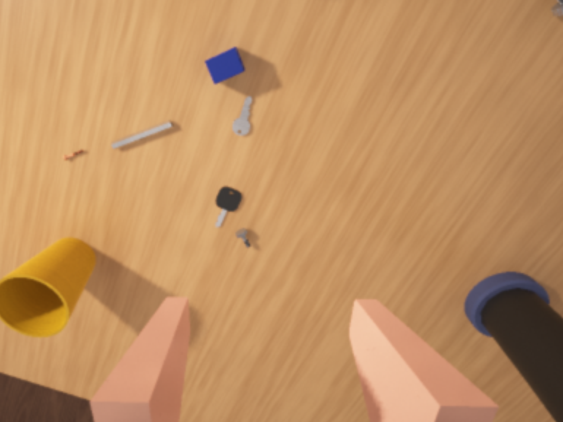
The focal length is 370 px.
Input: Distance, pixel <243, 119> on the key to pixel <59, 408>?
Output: approximately 196.9 centimetres
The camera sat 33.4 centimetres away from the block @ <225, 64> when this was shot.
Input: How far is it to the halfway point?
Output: 16.7 centimetres
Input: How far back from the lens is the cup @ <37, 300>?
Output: approximately 39.3 centimetres
